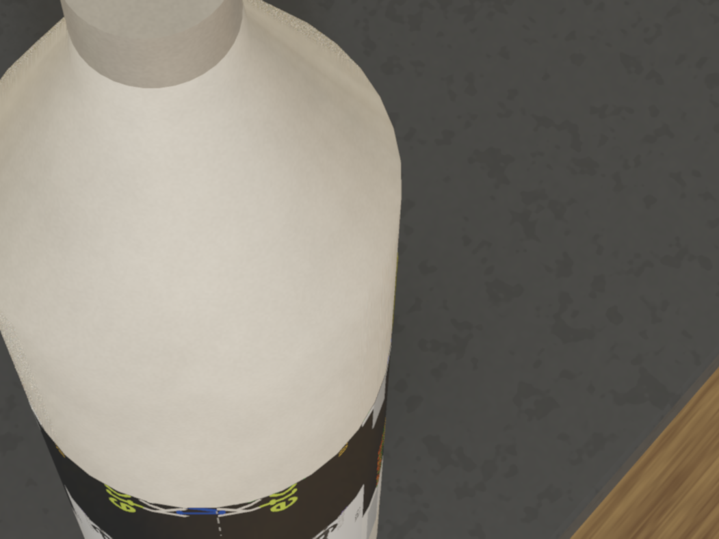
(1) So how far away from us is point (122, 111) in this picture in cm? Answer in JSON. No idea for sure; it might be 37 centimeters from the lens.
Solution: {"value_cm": 33}
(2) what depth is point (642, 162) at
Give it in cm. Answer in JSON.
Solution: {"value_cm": 65}
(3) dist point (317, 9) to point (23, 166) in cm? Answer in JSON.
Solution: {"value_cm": 33}
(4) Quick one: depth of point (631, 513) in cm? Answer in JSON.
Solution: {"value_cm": 143}
